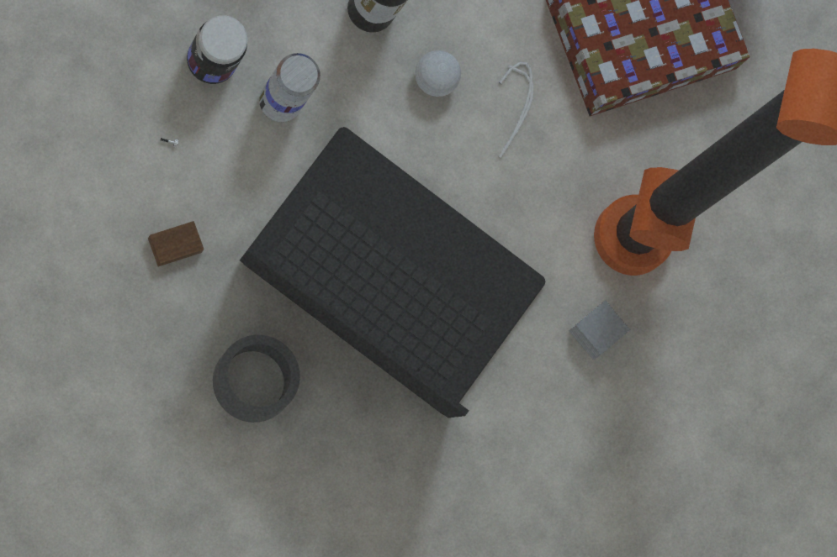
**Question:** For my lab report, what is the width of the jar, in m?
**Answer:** 0.06 meters, roughly.

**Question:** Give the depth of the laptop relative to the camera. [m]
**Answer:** The depth is 4.25 meters.

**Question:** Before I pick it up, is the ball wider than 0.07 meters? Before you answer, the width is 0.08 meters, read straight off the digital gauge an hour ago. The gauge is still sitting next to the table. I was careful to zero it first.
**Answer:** Yes

